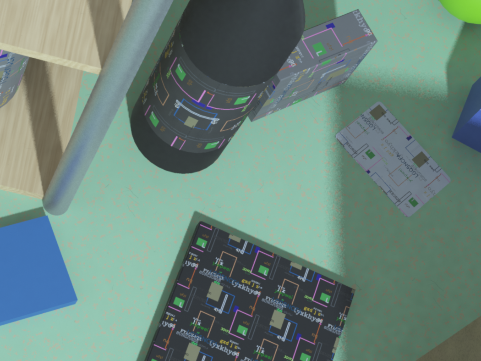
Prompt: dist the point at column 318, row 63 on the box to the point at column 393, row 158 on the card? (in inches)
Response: 4.7 in.

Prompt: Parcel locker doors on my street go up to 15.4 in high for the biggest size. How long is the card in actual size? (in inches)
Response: 3.4 in.

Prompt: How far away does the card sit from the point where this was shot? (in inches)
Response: 45.8 in.

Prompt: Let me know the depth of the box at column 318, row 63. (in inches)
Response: 43 in.

